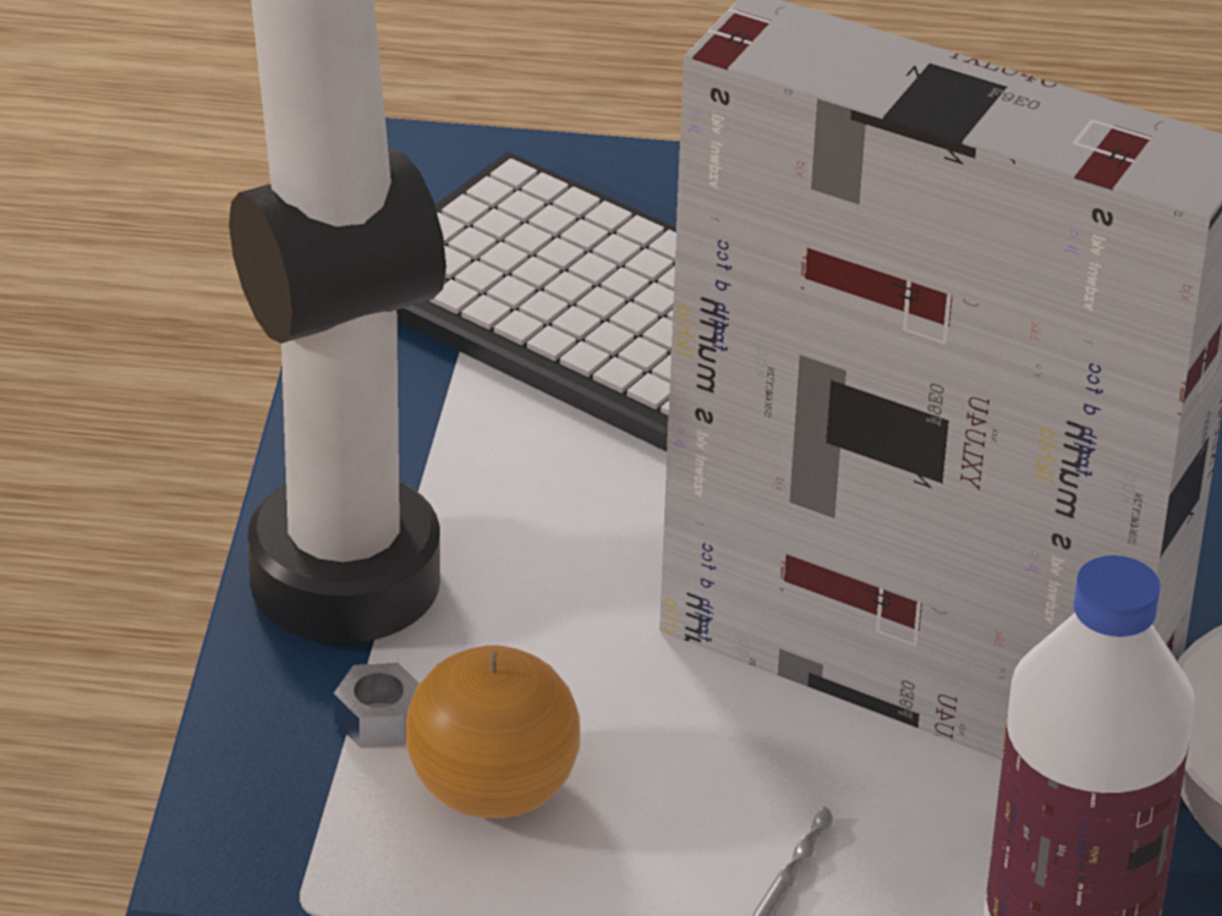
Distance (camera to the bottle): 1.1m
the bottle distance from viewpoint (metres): 1.1
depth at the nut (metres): 1.3
